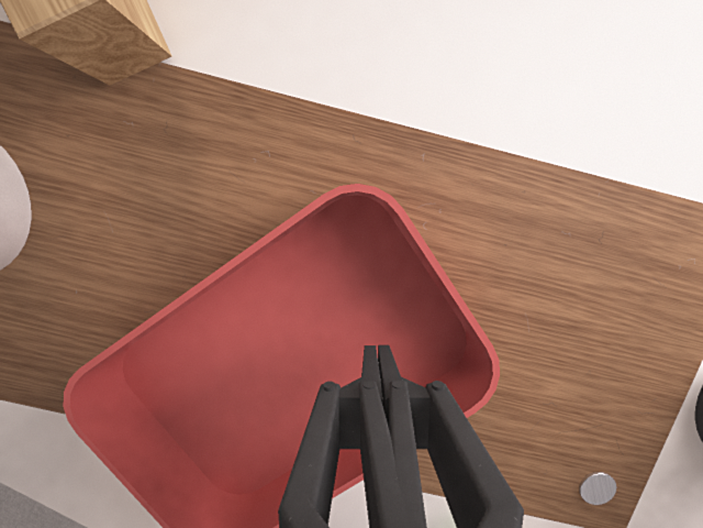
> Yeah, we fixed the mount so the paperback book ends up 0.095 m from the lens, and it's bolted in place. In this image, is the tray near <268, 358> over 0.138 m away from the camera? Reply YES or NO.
YES
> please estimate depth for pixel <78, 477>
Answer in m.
Approx. 0.213 m
